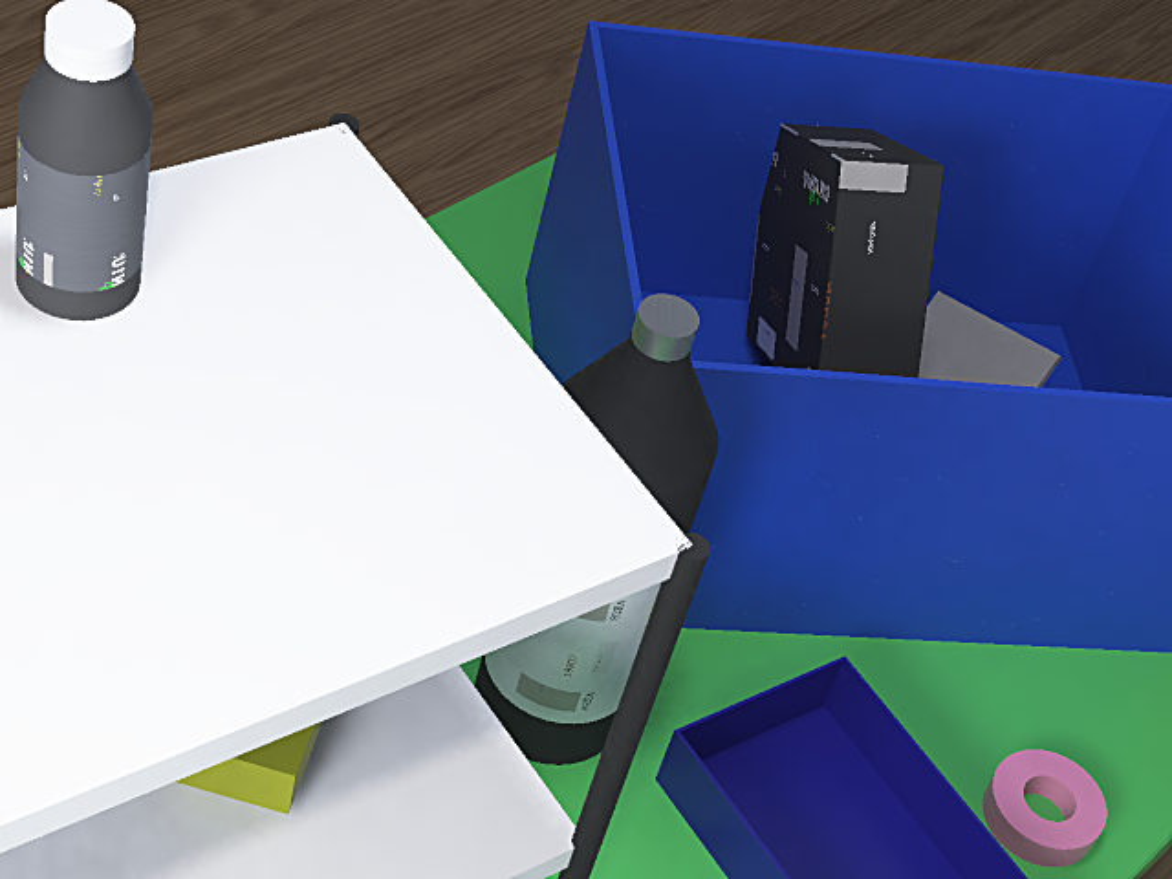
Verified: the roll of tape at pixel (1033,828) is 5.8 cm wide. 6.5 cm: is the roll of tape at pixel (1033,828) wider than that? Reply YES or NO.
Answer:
NO
